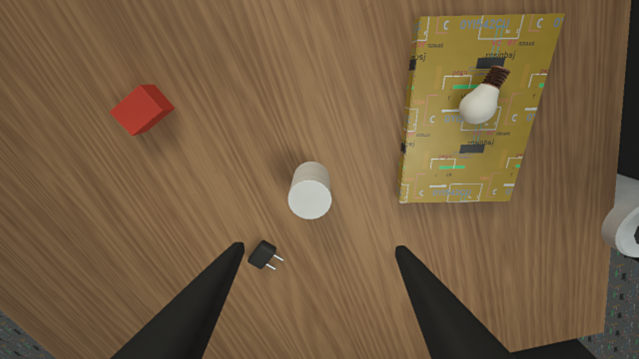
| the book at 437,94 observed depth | 25.2 centimetres |
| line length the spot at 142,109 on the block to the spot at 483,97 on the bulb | 32.4 centimetres |
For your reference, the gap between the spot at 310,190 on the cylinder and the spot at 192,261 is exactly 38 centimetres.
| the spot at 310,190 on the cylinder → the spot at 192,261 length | 38 centimetres |
